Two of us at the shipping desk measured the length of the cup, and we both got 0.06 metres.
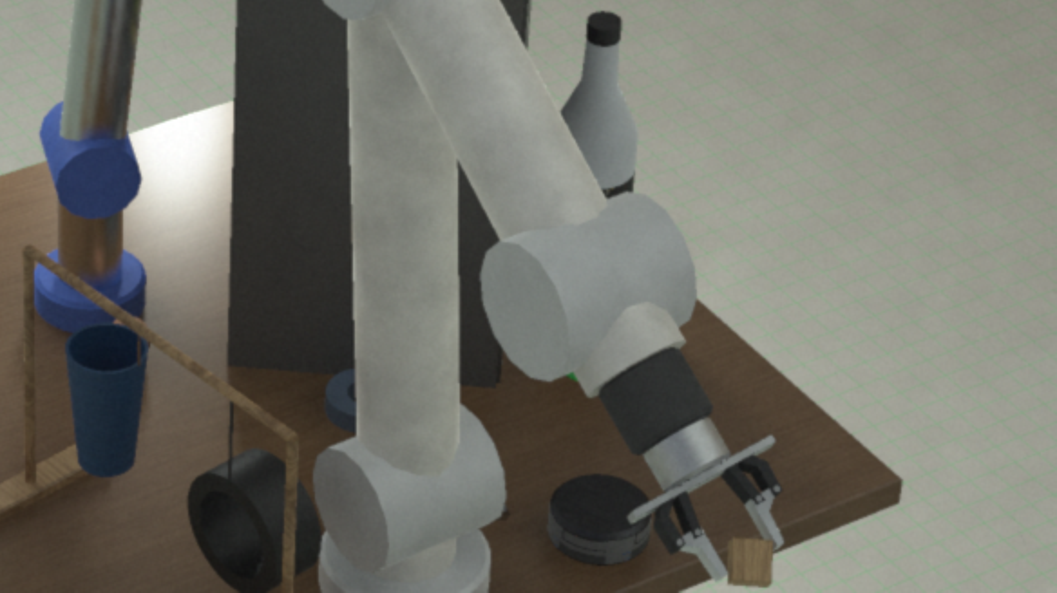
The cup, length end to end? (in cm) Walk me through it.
Actual span = 6.0 cm (your figure)
There's nothing to calculate: the length is 6.0 cm.
